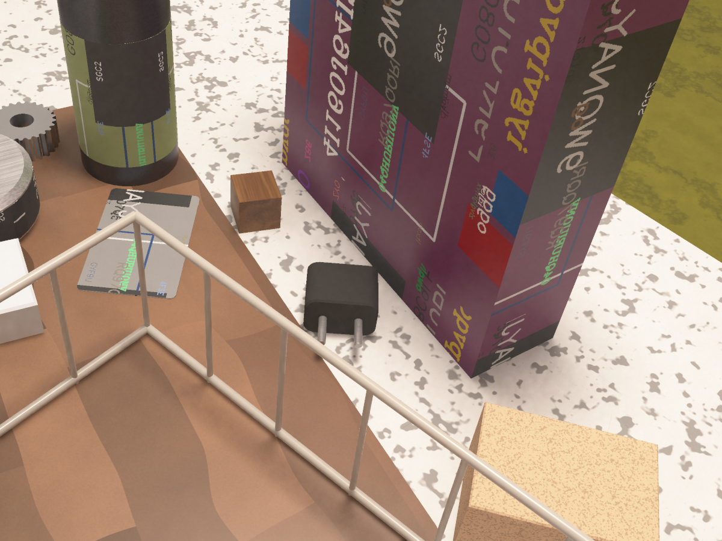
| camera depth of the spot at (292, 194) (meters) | 0.55 |
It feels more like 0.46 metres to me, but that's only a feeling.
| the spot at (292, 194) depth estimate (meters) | 0.55 |
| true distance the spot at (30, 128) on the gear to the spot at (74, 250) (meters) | 0.2 |
